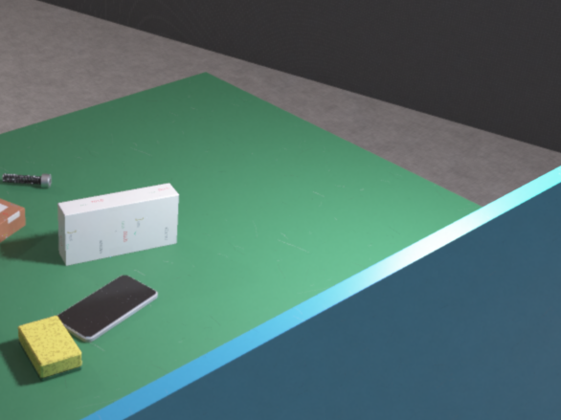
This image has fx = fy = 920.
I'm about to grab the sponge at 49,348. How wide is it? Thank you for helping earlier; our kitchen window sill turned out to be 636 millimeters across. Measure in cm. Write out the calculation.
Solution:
Depth ≈ 120.3 cm
Endpoints: (29, 359), (70, 336)
Size in pixels = √((70 - 29)² + (359 - 336)²) = 47 px
Actual size = depth · size in pixels / focal length = 120.3 · 47 / 920 = 6.1 cm
